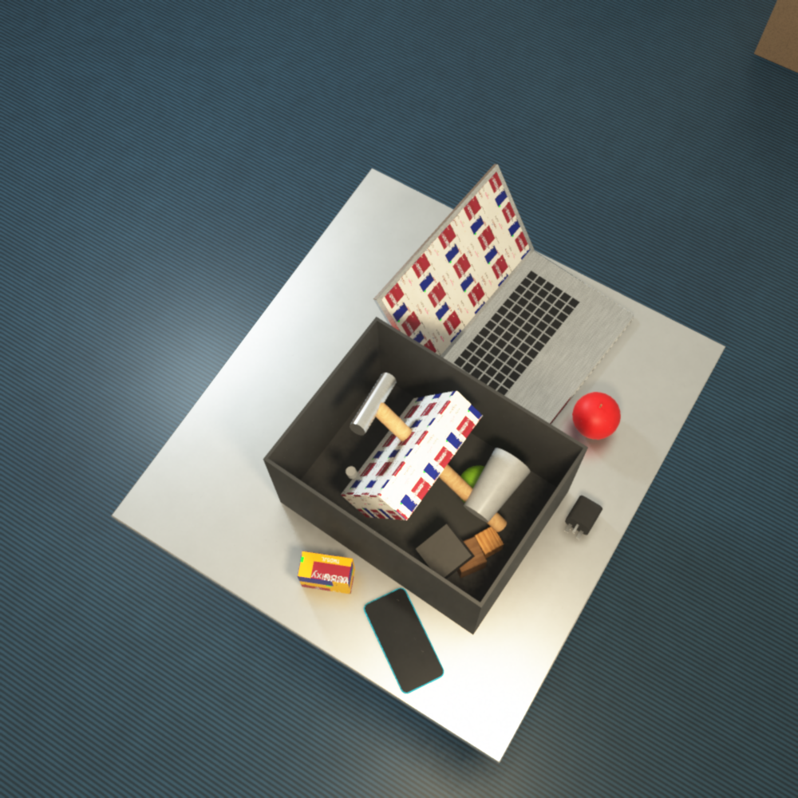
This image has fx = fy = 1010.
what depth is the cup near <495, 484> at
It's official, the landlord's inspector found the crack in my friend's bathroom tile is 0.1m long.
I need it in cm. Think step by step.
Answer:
Physical size ≈ 11.3 cm
Opposite edges: (475, 515), (514, 457)
Size in the image = √((514 - 475)² + (515 - 457)²) = 70 px
Distance = focal length · physical size / size in the image = 1010 · 11.3 / 70 = 163.0 cm
